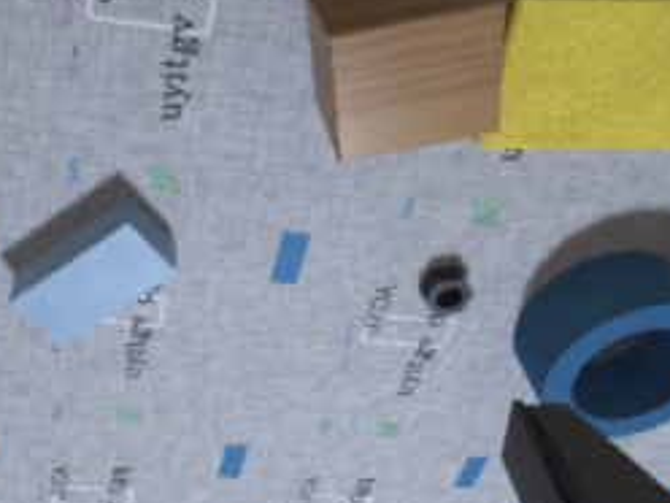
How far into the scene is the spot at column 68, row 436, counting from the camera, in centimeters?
50.6
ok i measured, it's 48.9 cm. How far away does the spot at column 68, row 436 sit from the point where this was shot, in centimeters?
48.9
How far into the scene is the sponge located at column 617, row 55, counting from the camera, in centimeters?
36.2
